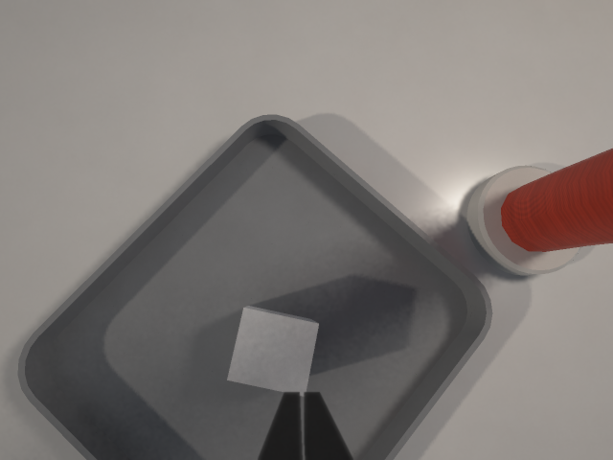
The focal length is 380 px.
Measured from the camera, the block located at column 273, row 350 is 24 cm away.
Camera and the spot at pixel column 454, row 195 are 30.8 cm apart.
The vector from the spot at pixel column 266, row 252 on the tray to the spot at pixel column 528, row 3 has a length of 32.4 cm.
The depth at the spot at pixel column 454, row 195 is 30.8 cm.
